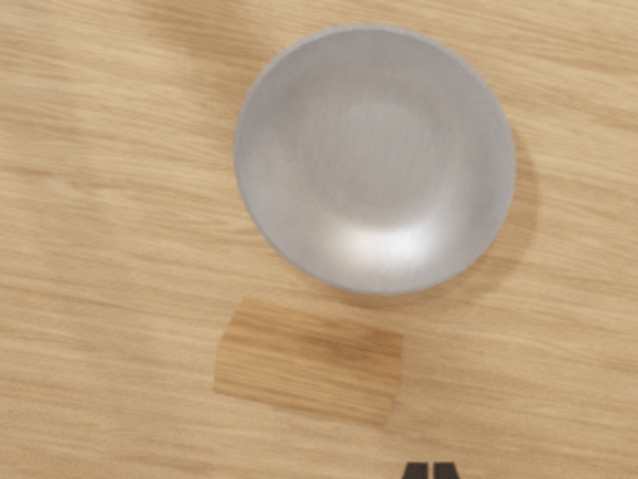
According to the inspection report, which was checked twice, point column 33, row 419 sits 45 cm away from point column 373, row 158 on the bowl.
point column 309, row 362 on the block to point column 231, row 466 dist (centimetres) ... 24
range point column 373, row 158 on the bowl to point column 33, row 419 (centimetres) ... 45
